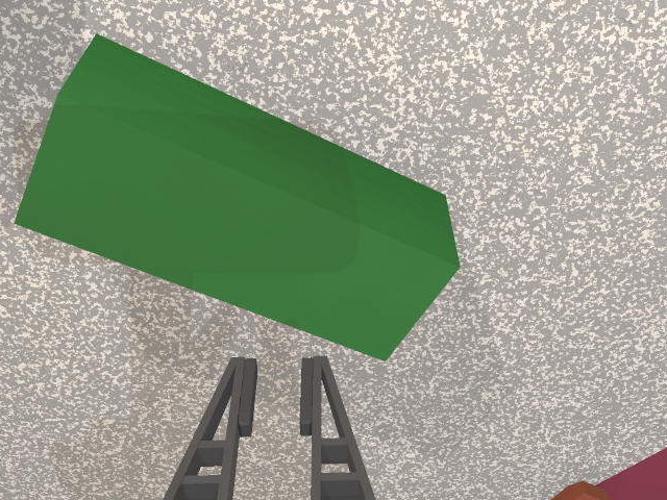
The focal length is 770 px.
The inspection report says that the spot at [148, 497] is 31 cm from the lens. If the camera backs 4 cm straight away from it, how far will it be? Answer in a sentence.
That would be 35 cm.
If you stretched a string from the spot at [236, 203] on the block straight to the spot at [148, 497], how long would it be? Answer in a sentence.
It comes to 17 cm.
